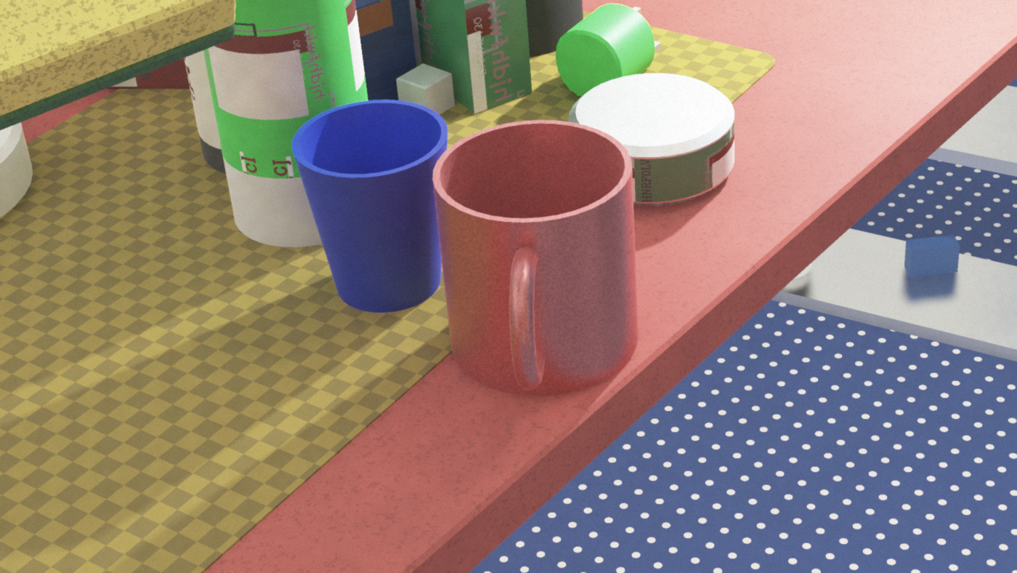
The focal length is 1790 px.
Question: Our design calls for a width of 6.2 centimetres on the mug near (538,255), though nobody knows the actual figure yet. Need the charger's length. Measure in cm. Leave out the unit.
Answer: 5.6

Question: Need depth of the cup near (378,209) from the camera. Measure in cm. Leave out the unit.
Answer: 80

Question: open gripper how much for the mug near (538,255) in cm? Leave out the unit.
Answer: 8.3

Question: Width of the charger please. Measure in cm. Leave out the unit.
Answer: 3.9

